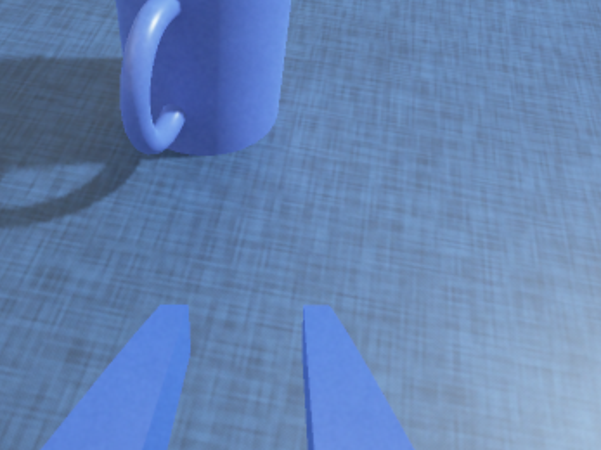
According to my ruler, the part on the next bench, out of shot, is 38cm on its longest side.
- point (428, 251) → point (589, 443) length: 8.5cm.
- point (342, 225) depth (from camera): 25cm.
